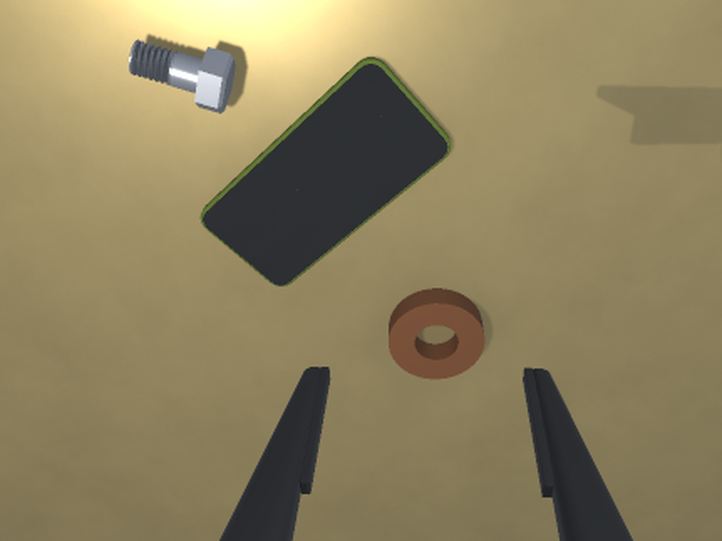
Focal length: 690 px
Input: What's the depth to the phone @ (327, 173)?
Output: The phone @ (327, 173) sits about 43.9 centimetres away.
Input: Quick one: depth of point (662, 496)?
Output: It's about 60 centimetres away.
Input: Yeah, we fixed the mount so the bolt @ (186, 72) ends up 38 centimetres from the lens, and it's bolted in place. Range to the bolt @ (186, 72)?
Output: That's 38 centimetres.
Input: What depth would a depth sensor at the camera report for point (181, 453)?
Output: That's 57.4 centimetres.
